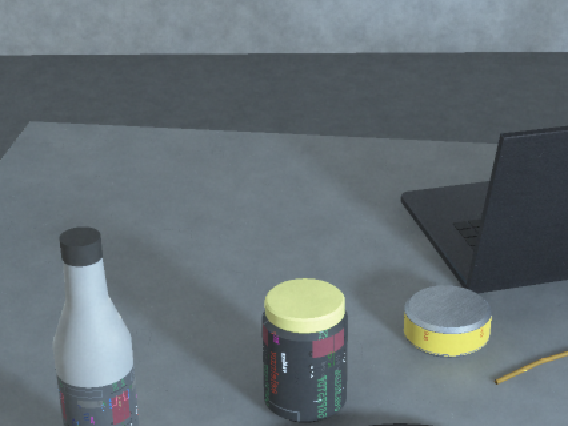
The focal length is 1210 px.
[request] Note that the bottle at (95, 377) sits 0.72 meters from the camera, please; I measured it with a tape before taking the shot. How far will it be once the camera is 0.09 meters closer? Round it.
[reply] 0.63 meters
